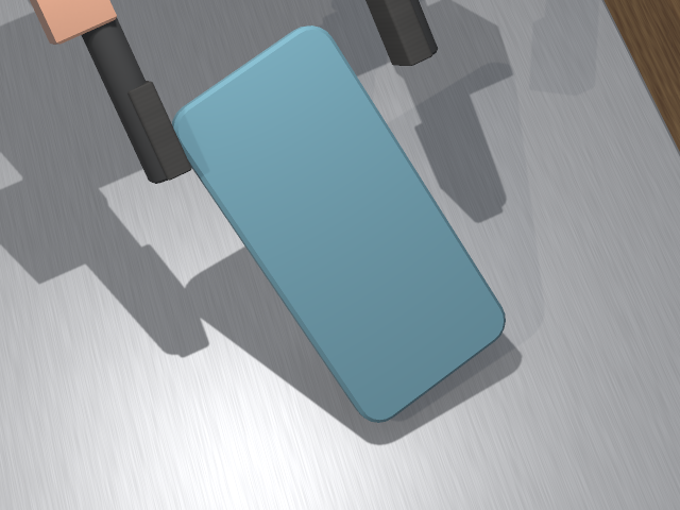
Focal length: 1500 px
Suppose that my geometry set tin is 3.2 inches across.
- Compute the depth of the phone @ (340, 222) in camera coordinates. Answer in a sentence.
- It's 23.1 inches away.
